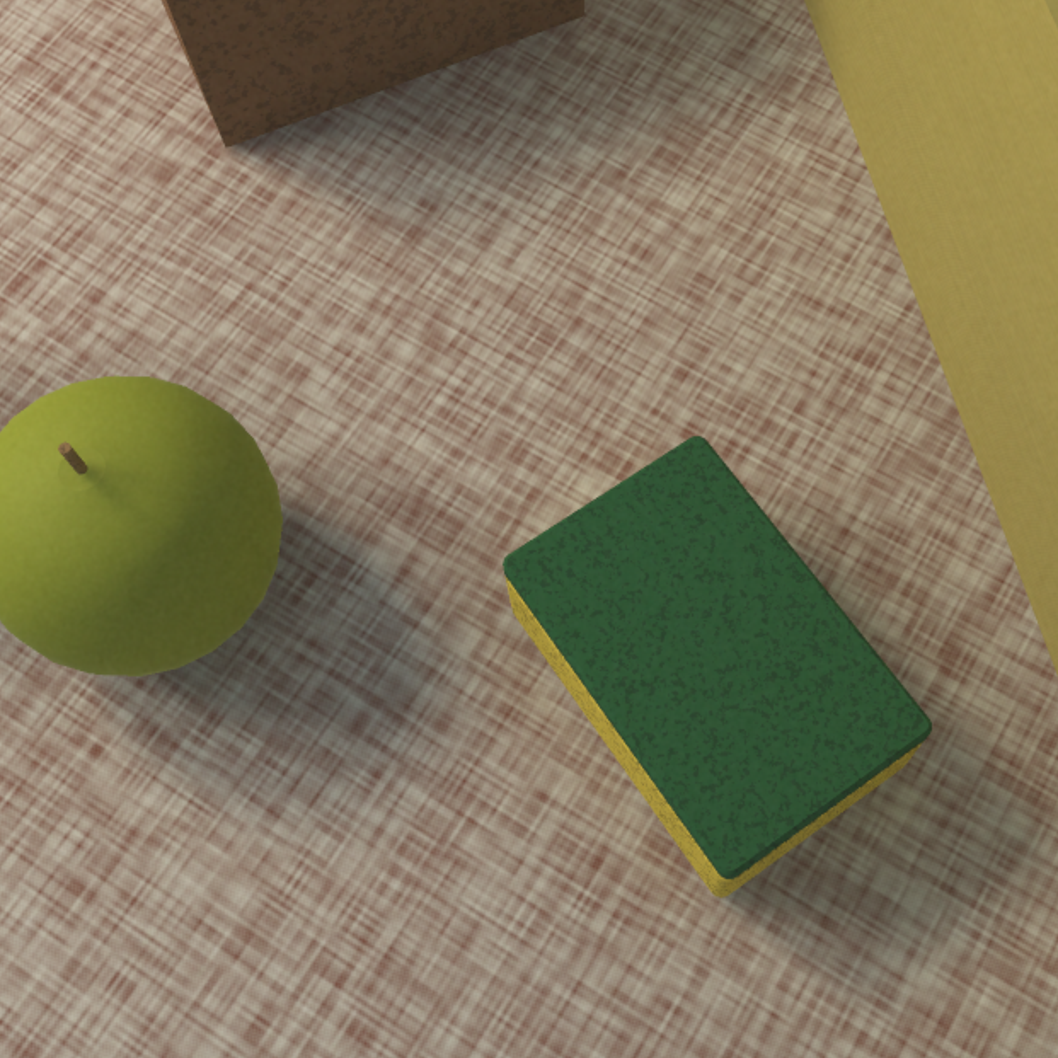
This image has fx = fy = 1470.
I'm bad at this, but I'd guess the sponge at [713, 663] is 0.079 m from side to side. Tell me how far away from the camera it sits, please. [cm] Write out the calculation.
Physical span ≈ 5.9 cm
Edge pixels: (602, 736), (817, 580)
Span in pixels = √((817 − 602)² + (736 − 580)²) = 266 px
Depth = focal length × physical span ÷ span in pixels = 1470 × 5.9 ÷ 266 = 32.6 cm
